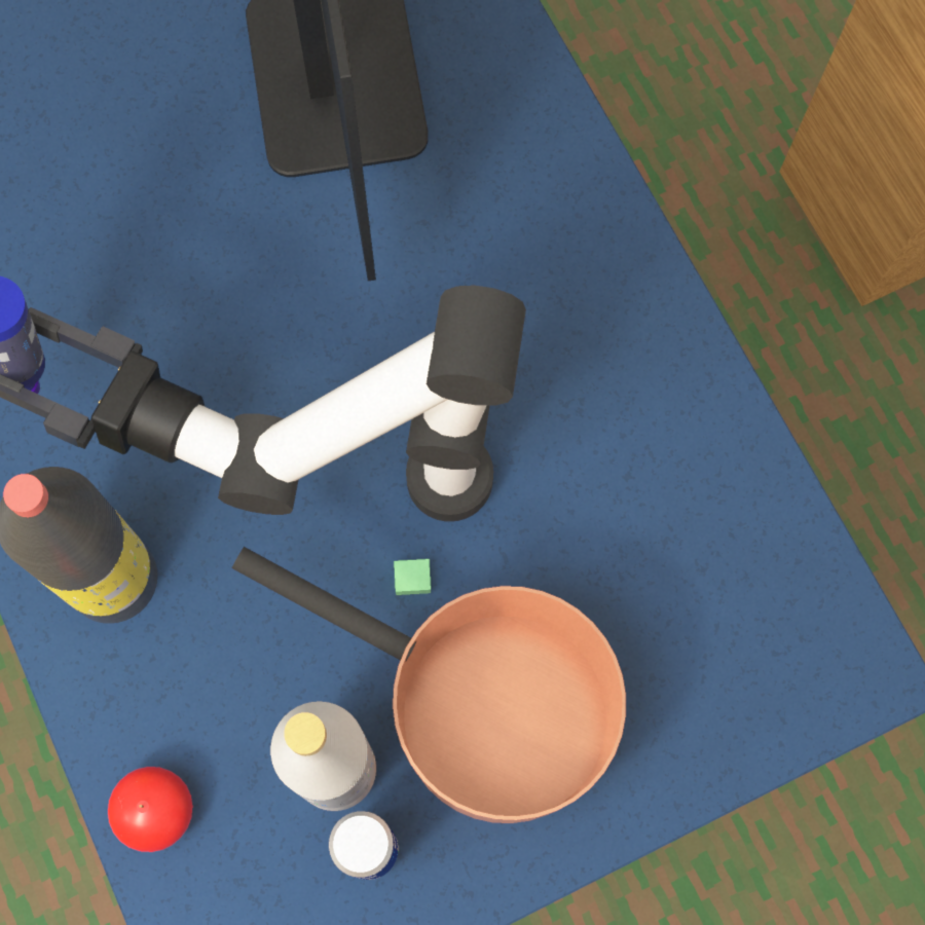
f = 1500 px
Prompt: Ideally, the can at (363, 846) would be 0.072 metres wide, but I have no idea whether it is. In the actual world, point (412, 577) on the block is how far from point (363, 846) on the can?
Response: I get 0.28 metres.

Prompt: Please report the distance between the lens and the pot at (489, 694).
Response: It's roughly 1.399 metres from the lens.

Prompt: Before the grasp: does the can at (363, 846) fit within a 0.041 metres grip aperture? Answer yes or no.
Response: no

